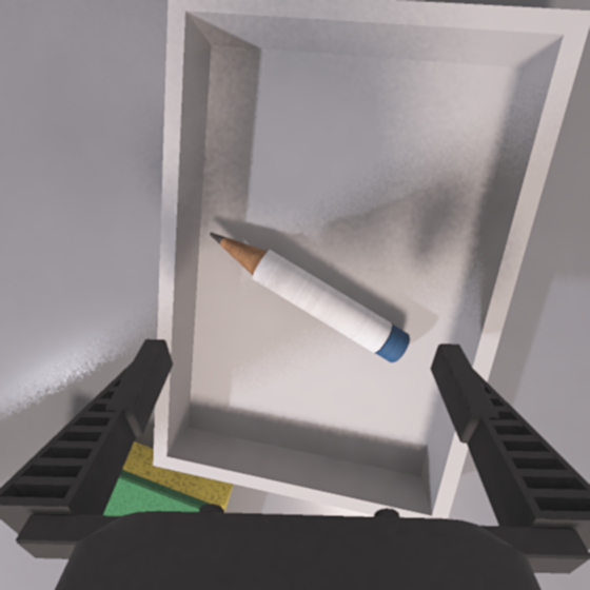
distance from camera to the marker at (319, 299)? Approximately 15.8 centimeters
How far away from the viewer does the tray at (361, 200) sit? Approximately 16.2 centimeters
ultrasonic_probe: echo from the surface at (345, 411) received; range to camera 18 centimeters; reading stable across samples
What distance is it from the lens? 18 centimeters
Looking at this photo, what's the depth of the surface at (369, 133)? Approximately 14.9 centimeters
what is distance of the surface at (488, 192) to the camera Approximately 14.7 centimeters
